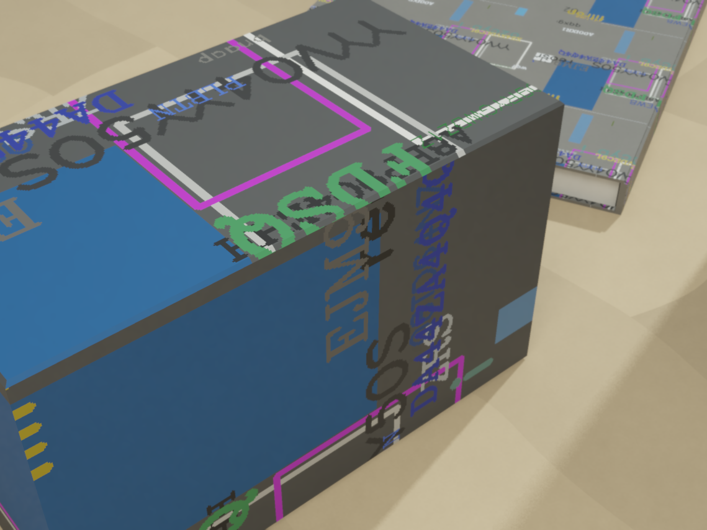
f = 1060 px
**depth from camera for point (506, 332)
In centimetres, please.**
25.9 cm.

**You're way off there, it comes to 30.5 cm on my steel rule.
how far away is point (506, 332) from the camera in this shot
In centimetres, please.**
30.5 cm.

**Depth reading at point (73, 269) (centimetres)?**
21.4 cm.

